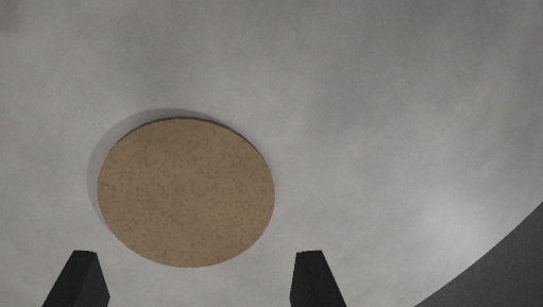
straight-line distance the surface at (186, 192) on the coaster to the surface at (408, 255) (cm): 17.1
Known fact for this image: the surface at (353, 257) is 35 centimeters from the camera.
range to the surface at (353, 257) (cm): 35
